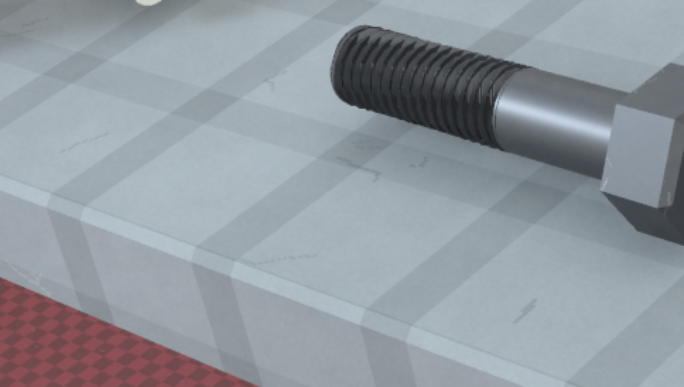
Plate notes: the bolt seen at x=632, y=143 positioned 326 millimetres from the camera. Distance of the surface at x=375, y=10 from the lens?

Around 433 millimetres.

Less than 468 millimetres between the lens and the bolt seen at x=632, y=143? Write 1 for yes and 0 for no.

1

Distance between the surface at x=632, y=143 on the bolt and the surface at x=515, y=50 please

Around 82 millimetres.

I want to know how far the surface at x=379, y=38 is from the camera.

Around 376 millimetres.

